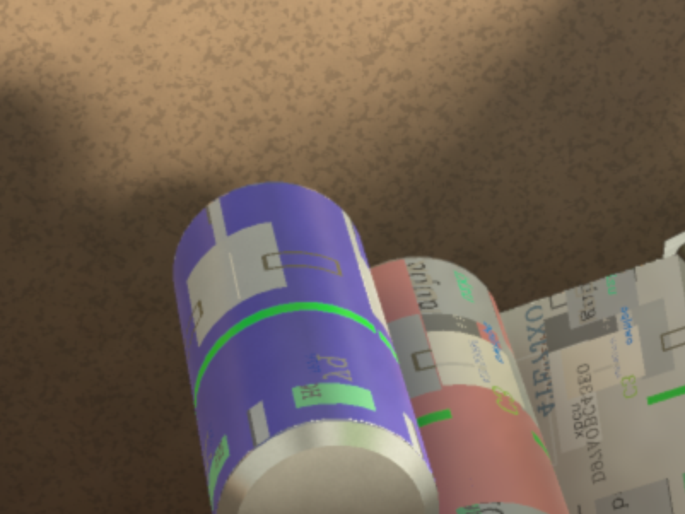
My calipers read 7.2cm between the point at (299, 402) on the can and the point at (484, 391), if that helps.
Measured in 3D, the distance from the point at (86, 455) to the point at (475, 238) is 12cm.
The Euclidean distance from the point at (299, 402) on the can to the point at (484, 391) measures 7.2cm.
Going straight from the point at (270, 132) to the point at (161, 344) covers 7cm.
